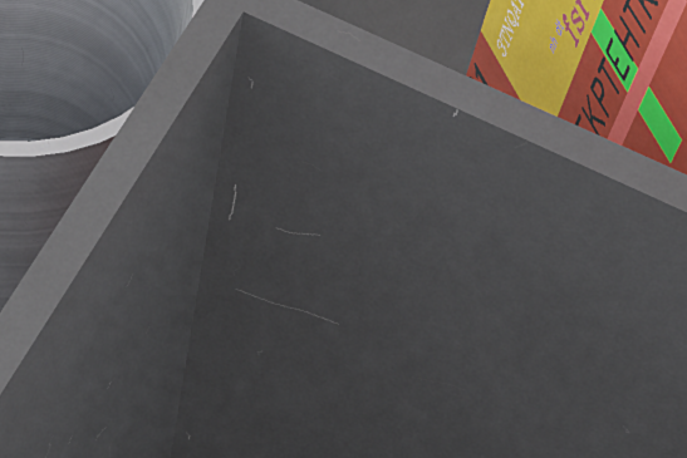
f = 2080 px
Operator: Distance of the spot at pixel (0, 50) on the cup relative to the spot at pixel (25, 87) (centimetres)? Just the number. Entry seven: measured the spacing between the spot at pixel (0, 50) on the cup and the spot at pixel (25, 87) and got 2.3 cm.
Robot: 2.3
